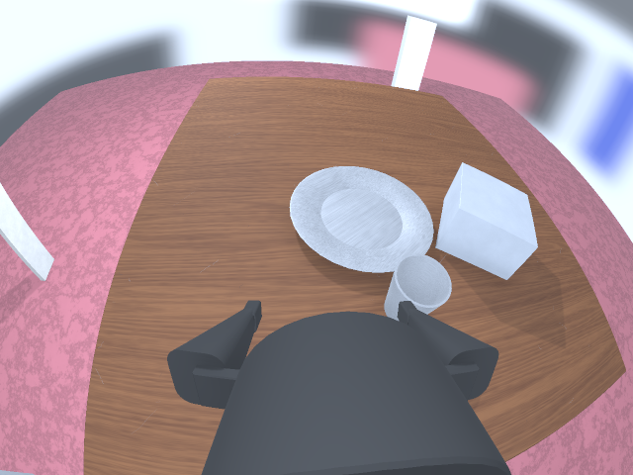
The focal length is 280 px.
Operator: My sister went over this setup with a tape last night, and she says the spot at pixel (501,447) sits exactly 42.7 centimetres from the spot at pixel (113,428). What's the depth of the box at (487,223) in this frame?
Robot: About 32.9 centimetres.
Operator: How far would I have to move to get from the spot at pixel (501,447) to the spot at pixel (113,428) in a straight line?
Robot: 42.7 centimetres.
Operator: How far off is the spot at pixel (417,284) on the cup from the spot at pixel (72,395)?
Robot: About 135 centimetres.
